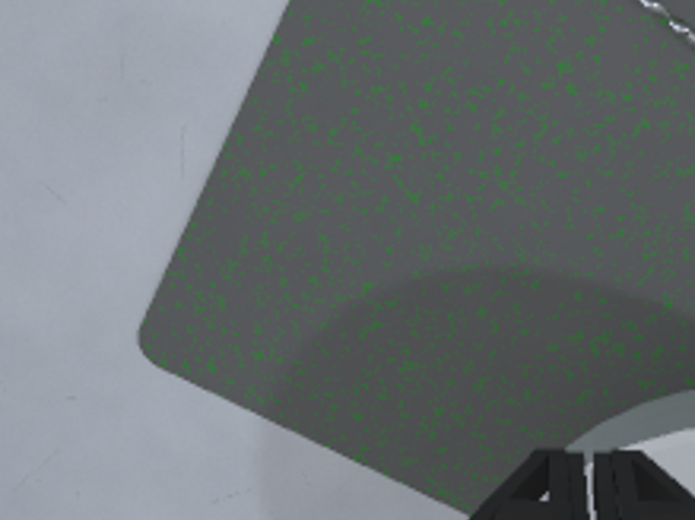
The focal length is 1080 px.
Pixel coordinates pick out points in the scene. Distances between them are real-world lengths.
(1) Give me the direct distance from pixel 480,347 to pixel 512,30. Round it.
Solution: 8 centimetres
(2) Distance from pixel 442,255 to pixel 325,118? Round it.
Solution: 4 centimetres
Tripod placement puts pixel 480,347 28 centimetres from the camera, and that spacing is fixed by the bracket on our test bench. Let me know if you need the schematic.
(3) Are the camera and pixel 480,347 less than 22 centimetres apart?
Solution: no
